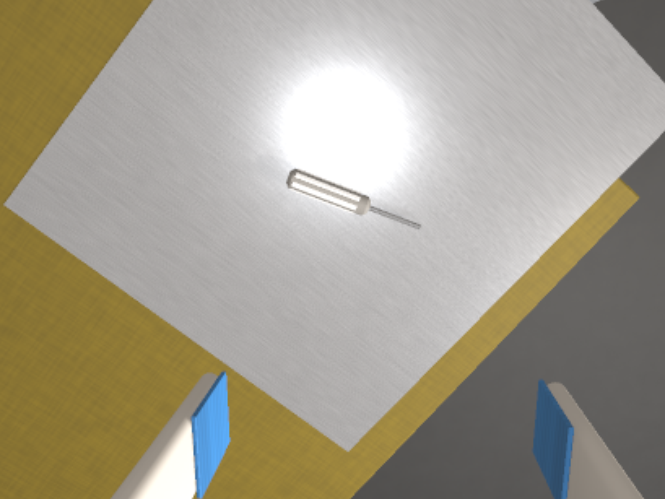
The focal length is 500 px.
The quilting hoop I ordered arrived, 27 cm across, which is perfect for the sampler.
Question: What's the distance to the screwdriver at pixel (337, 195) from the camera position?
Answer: Roughly 39.7 cm from the viewpoint.

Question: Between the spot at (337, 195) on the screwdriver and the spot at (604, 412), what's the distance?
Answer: Roughly 137.3 cm in a straight line.

